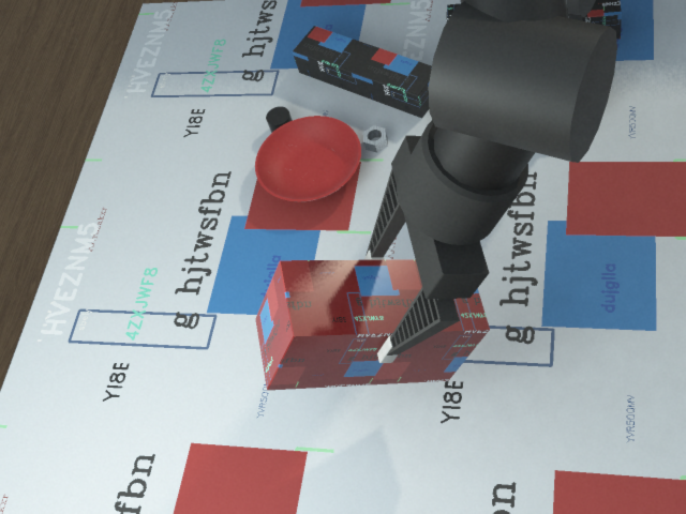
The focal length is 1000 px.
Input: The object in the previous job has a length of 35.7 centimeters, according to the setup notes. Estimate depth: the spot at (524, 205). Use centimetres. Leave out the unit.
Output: 105.2
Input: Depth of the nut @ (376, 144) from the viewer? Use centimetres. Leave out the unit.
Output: 112
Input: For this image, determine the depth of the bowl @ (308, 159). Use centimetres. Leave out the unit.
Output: 114
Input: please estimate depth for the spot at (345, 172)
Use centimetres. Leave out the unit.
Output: 111.2
